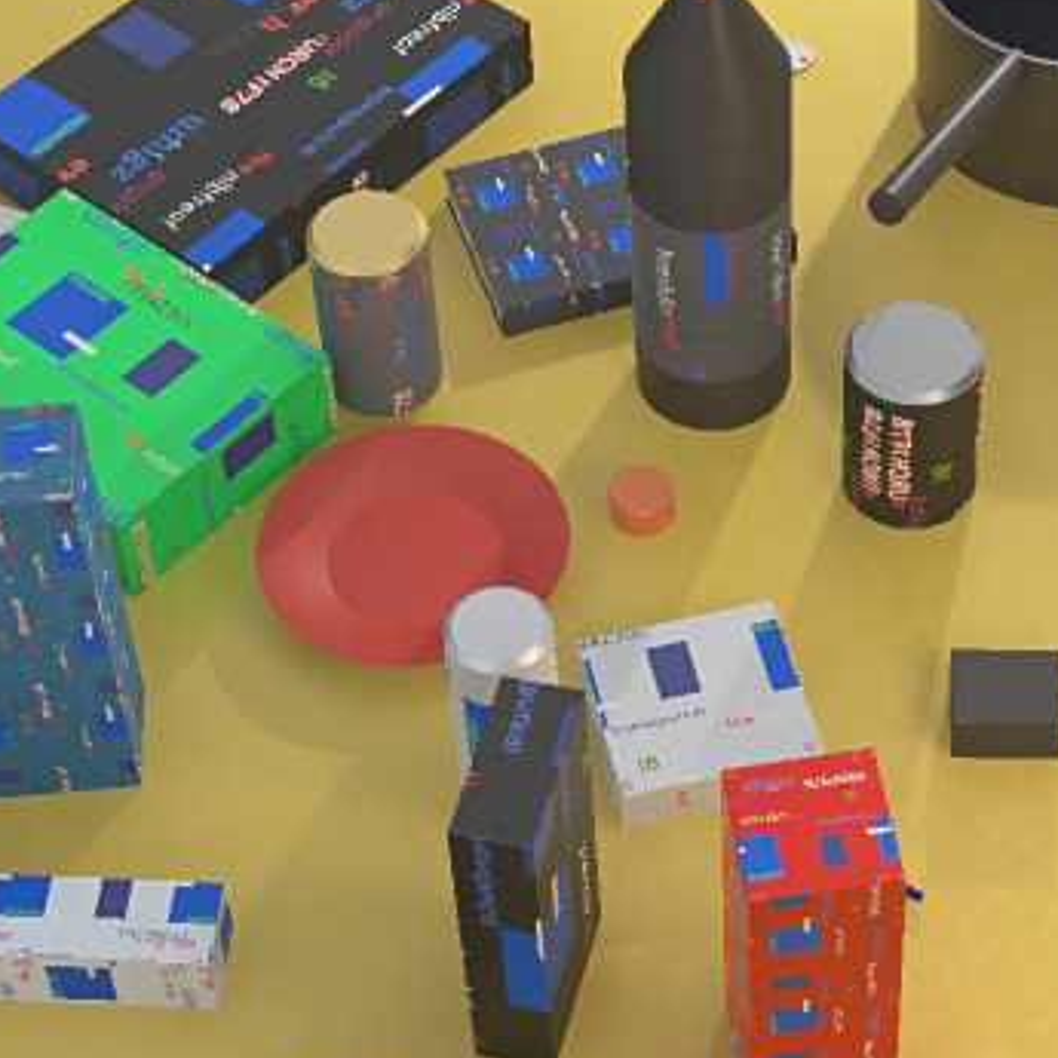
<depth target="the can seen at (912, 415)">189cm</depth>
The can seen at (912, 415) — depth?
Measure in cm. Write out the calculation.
Depth ~ 189.0 cm (your figure)
Answer: 189.0 cm
